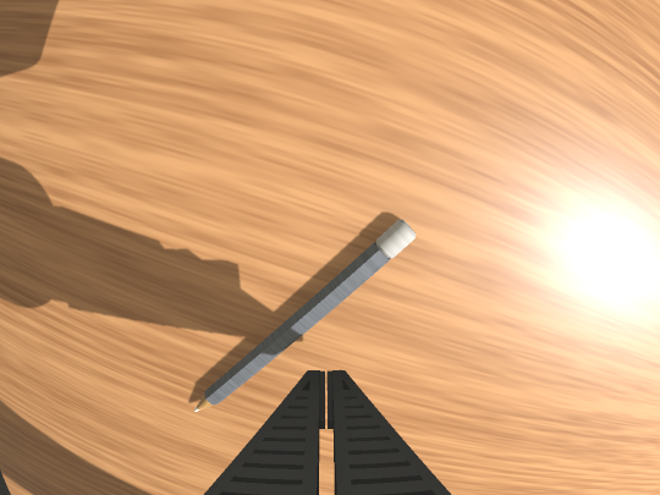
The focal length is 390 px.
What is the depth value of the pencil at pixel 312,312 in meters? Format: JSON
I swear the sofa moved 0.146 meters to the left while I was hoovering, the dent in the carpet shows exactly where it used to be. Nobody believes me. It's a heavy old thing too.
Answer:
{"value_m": 0.139}
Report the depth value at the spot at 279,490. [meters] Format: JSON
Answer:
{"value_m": 0.074}
